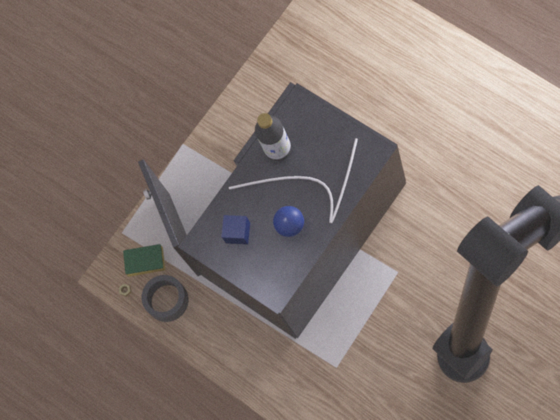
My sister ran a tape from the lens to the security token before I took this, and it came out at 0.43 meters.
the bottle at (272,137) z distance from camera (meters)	3.06
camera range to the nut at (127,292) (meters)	3.42
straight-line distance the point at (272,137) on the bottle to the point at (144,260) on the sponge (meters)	0.55
